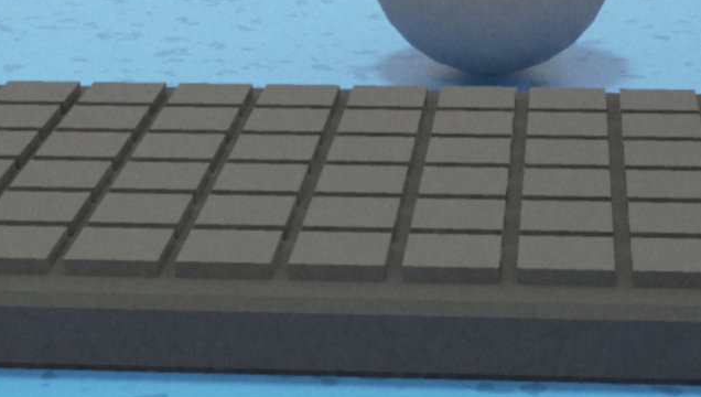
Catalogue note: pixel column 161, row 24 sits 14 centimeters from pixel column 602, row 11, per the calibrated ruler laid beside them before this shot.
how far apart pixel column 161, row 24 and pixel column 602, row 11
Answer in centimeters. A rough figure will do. 14 centimeters.
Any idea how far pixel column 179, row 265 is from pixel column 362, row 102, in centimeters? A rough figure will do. About 11 centimeters.
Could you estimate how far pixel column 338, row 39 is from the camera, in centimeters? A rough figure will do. About 64 centimeters.
